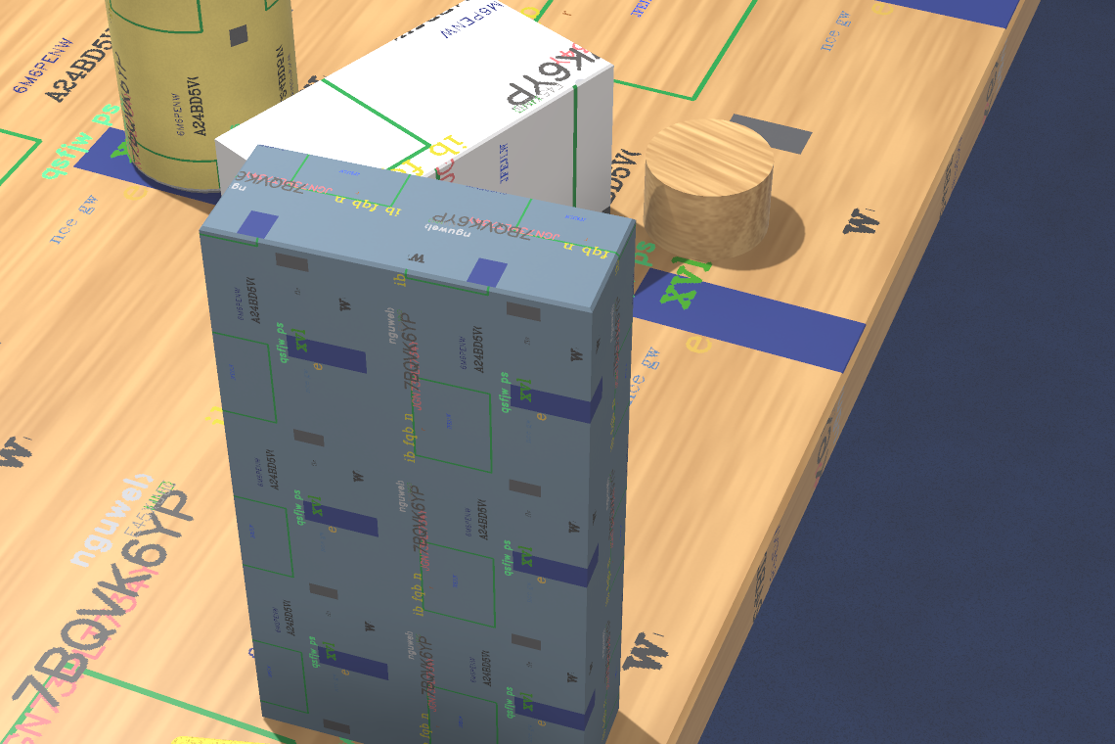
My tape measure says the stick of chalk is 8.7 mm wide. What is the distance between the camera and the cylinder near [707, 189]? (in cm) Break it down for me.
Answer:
True size ≈ 4.4 cm
Endpoints: (645, 186), (771, 192)
Size in the image = √((771 − 645)² + (192 − 186)²) = 126 px
Focal length ≈ 2300 px
Depth = focal length × true size ÷ size in the image = 2300 × 4.4 ÷ 126 = 80.3 cm
